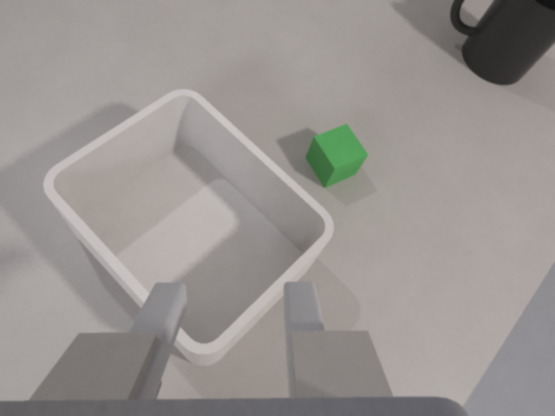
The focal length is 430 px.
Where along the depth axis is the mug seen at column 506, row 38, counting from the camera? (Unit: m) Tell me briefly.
Somewhere near 0.434 metres.
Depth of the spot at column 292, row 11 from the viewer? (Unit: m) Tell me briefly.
0.48 metres from the camera.
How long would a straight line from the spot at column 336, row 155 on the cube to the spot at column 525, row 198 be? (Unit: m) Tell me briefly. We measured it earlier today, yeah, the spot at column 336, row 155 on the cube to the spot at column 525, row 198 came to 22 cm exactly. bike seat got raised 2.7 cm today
Straight line: 0.22 metres.
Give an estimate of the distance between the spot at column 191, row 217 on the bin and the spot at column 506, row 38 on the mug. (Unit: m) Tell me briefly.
0.39 metres
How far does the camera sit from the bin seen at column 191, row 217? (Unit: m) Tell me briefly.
0.386 metres.
